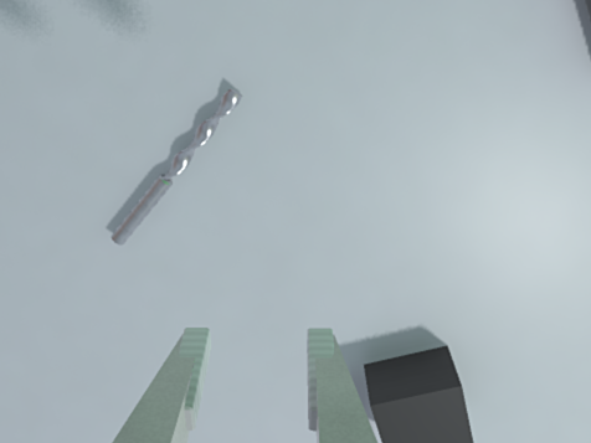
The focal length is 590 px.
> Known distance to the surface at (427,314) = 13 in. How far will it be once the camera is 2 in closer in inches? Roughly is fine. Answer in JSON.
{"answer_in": 11}
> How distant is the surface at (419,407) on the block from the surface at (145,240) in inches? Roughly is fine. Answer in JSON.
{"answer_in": 7}
